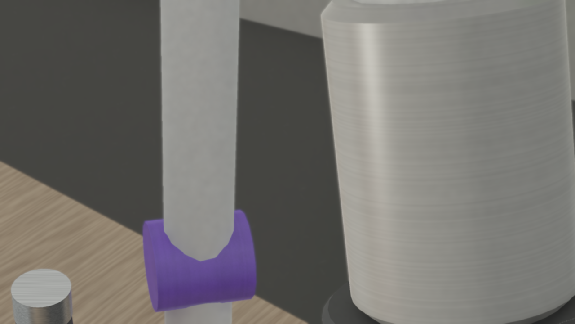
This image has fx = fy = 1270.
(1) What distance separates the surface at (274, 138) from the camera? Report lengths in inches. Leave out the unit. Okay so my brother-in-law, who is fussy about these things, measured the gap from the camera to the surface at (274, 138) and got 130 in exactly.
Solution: 130
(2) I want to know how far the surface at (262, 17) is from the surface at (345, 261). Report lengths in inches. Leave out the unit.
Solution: 45
